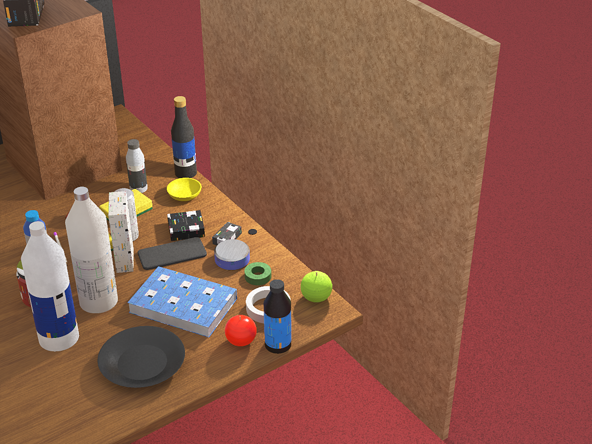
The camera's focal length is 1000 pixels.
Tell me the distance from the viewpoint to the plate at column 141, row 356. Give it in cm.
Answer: 216 centimeters
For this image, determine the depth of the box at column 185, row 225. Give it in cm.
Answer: 249 centimeters
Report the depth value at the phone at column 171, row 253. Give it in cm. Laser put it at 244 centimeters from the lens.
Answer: 244 centimeters
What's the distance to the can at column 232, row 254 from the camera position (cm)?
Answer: 239 centimeters
